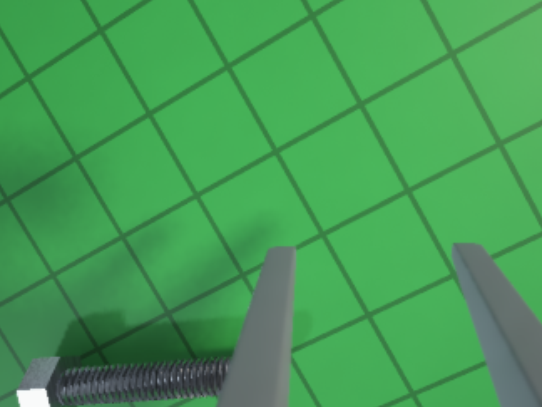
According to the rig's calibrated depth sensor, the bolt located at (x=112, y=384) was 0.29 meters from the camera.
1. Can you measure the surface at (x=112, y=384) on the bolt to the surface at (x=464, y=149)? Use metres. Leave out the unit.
0.23
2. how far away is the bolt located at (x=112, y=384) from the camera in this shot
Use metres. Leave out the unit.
0.29
